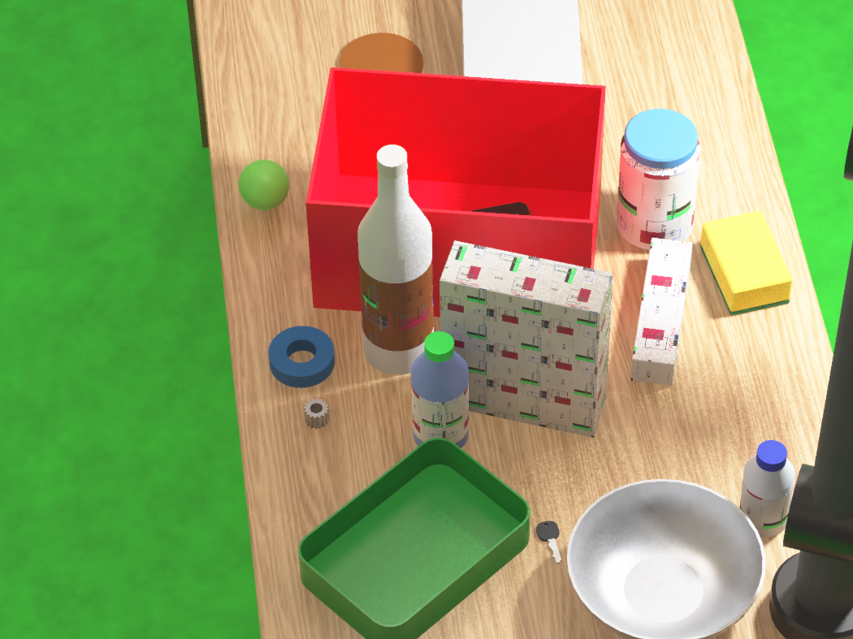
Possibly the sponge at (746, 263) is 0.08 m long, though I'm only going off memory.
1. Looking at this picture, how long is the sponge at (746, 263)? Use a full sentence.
The true length of the sponge at (746, 263), not its pixel size, is 0.11 m.
